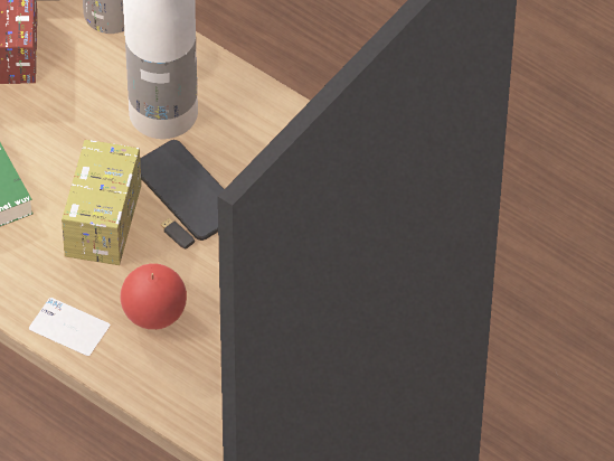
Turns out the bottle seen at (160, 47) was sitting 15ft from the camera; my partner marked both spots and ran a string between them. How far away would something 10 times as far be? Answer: 150ft
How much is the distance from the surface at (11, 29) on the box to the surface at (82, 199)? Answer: 0.9ft
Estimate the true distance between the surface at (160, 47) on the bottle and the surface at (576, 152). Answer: 4.5ft
